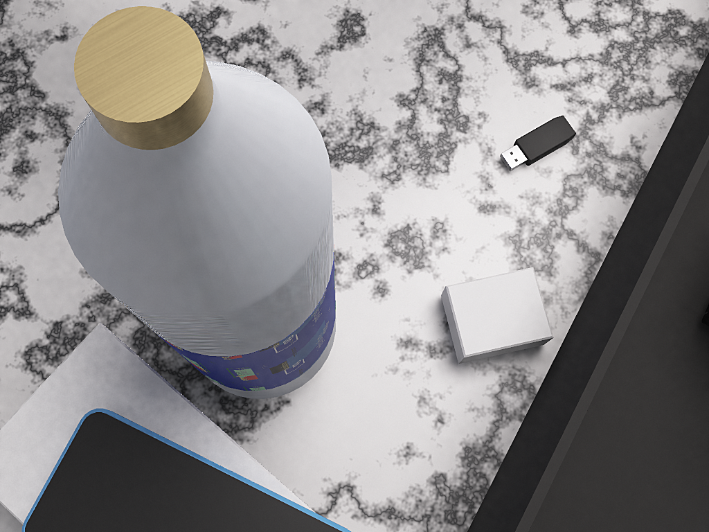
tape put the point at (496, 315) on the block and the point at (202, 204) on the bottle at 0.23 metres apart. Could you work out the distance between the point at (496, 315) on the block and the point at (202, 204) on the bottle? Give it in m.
0.23 metres

